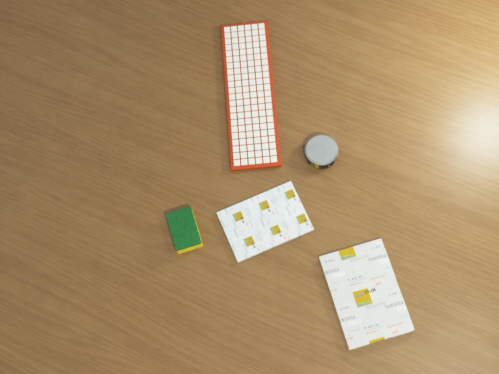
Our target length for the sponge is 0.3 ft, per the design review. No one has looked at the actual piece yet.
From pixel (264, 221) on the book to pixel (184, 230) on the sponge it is 0.7 ft.
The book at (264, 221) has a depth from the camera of 6 ft.
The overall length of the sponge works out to 0.4 ft.
